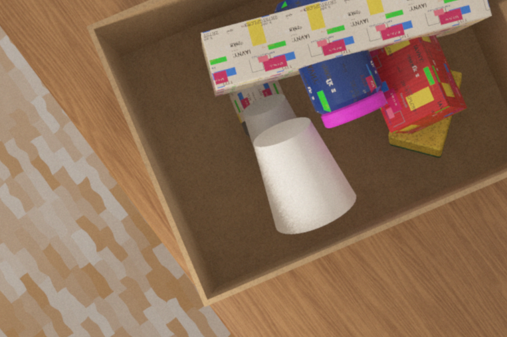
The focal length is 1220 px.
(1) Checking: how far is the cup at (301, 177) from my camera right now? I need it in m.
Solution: 1.22
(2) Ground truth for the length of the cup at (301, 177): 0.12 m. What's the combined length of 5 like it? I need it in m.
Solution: 0.6
